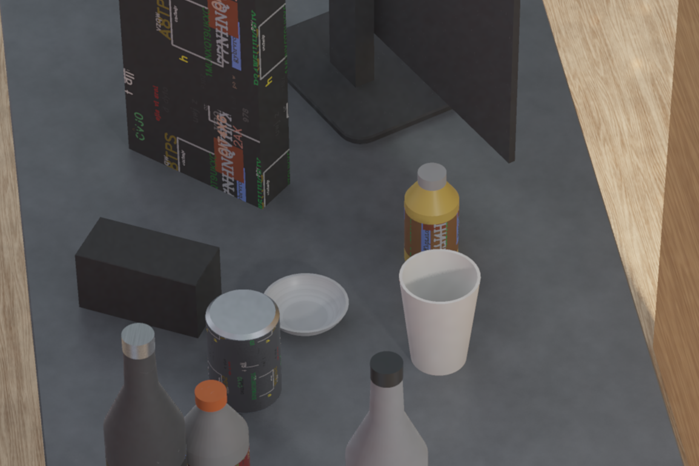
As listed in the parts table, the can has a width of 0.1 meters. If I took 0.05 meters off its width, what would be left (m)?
0.05 meters.
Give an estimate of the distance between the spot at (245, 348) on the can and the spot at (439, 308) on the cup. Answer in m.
0.27 meters.
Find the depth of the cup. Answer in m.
4.47 meters.
